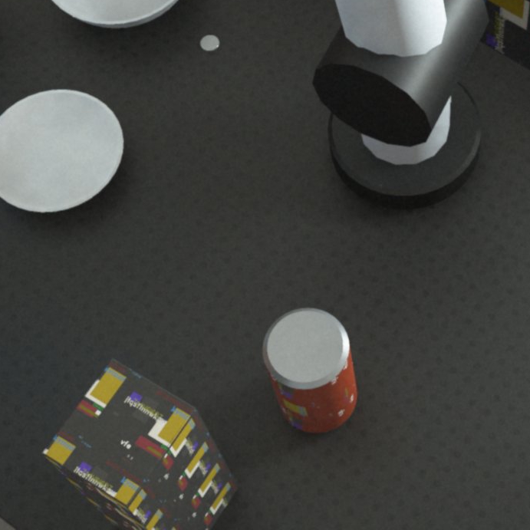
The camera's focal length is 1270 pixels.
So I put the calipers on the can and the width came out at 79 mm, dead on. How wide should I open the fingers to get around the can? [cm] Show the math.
True size ~ 7.9 cm (from the question)
So the width is 7.9 cm.
